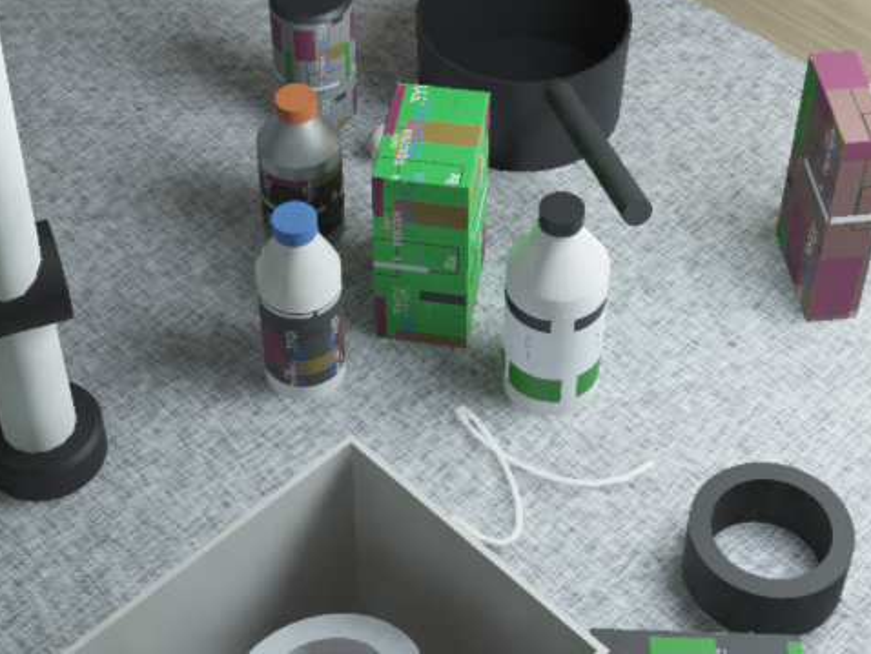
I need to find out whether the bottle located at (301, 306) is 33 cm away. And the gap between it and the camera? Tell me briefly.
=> 126 cm or so.
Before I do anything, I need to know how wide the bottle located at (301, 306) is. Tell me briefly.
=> 6 cm
